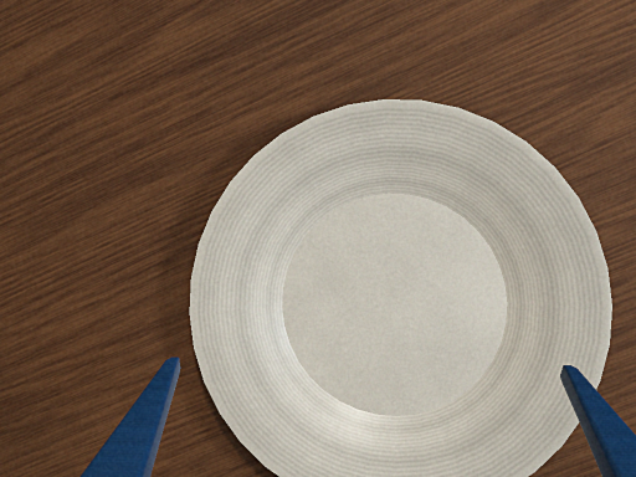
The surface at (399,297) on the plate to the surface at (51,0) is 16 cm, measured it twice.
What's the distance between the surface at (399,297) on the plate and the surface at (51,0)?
16 cm
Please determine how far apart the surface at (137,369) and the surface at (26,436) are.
5 cm
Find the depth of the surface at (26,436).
22.9 cm
